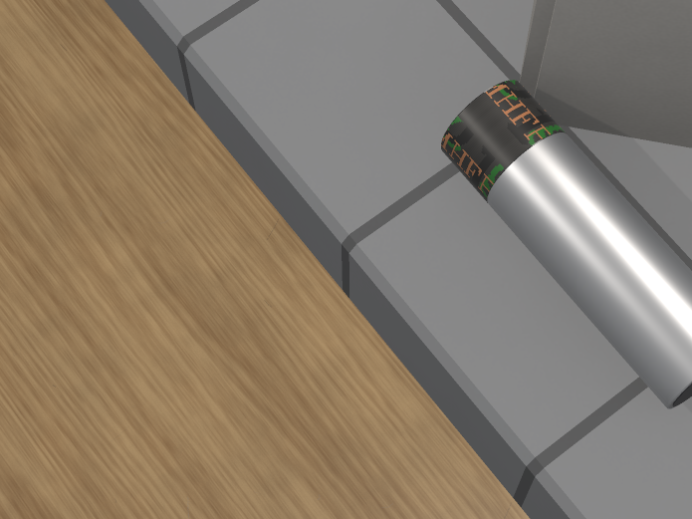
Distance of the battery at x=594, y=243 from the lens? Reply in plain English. Estimated at 27.9 cm.
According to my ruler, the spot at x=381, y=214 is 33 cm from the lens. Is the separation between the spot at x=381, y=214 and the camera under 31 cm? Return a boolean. False
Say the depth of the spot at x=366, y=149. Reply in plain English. 33.6 cm from the camera.
